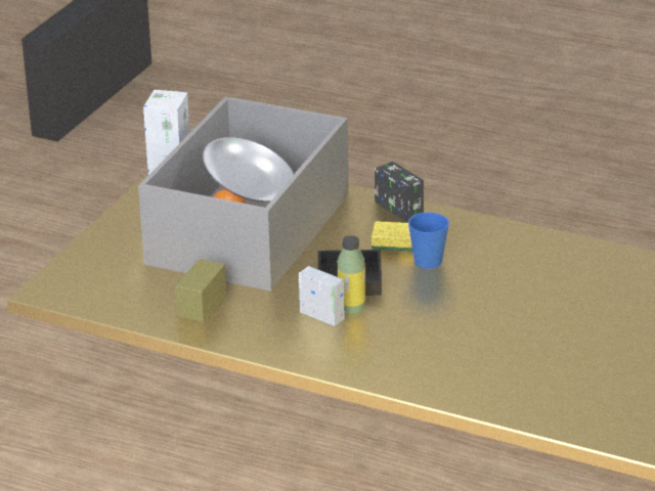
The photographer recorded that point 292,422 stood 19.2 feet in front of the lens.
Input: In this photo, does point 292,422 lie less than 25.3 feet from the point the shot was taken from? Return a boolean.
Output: true
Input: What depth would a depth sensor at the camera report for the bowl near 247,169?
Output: around 16.5 feet
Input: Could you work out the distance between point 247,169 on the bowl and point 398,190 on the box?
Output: around 1.2 feet
